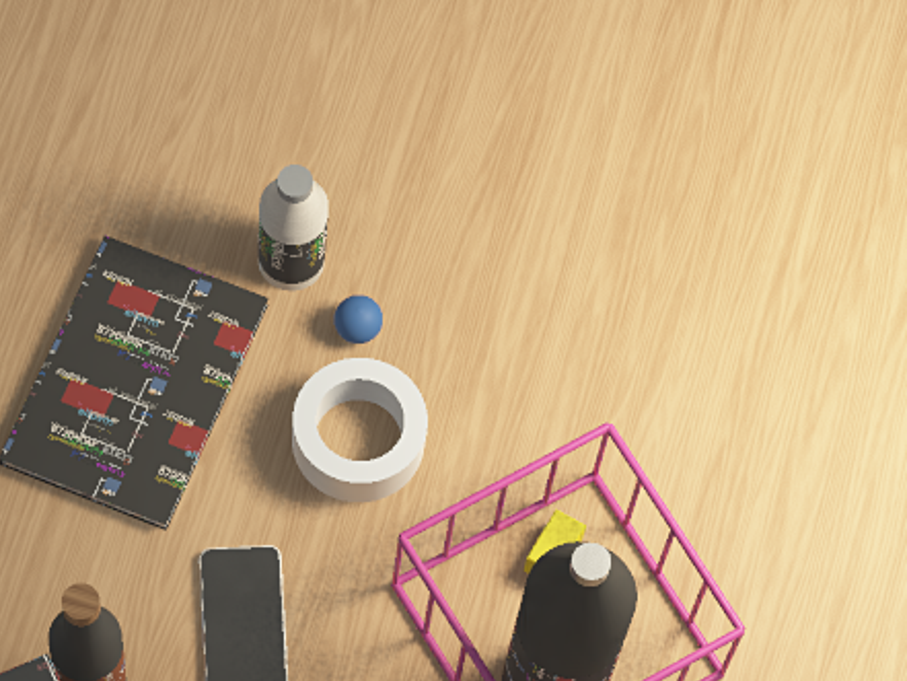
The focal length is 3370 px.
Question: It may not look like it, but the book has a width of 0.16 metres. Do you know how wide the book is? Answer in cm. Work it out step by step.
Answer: Physical size = 16.0 cm (your figure)
Answer: 16.0 cm
